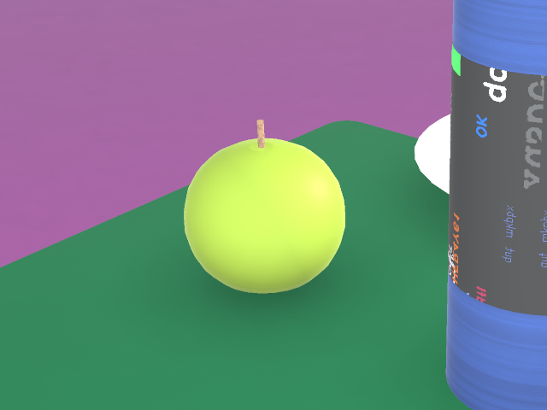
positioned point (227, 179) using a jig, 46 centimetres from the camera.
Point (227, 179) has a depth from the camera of 46 centimetres.
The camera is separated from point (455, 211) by 39.4 centimetres.
